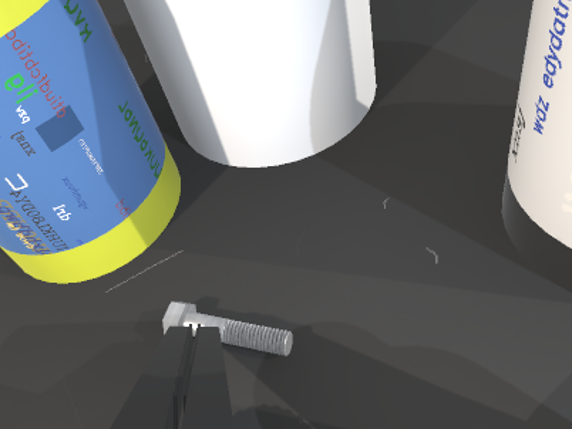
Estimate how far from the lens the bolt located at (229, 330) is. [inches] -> 5.2 inches
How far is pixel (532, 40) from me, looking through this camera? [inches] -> 4.2 inches
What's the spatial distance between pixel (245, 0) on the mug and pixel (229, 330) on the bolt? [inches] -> 3.1 inches
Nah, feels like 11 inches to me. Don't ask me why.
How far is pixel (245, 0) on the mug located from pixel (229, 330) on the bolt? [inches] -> 3.1 inches
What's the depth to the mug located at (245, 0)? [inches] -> 5.2 inches
